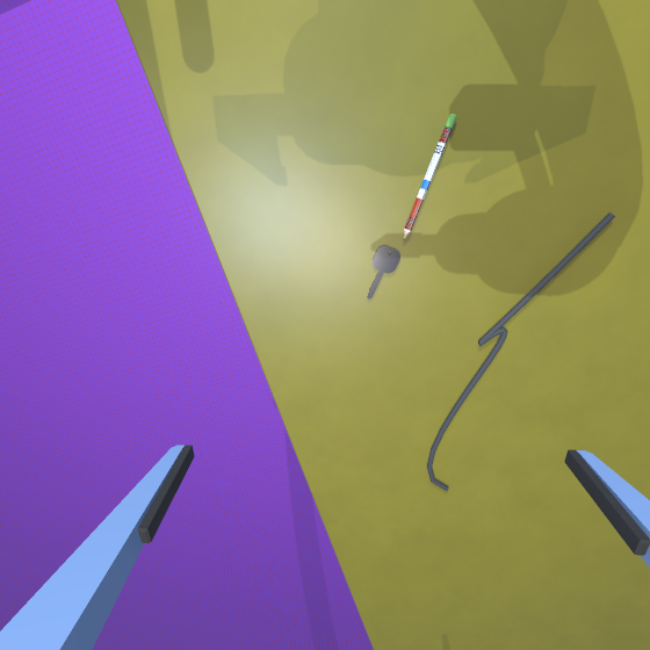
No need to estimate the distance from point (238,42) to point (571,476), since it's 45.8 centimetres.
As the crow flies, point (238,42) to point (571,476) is 45.8 centimetres.
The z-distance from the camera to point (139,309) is 104.7 centimetres.
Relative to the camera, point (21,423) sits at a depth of 121.4 centimetres.
